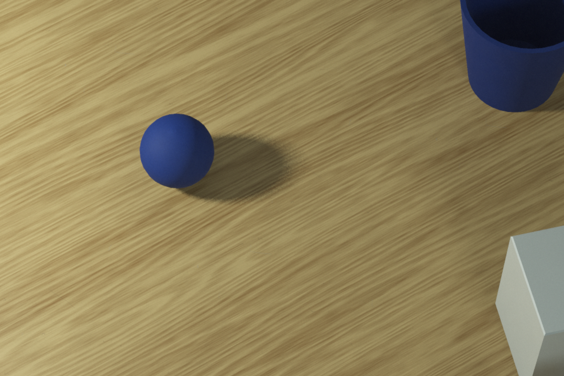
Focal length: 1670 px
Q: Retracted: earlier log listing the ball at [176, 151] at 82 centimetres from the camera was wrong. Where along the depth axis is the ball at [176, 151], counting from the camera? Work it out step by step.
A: True size ≈ 4.2 cm
Opposite edges: (140, 151), (213, 151)
Apparent size = 213 − 140 = 73 px
Distance = focal length × true size / apparent size = 1670 × 4.2 / 73 = 96.1 cm
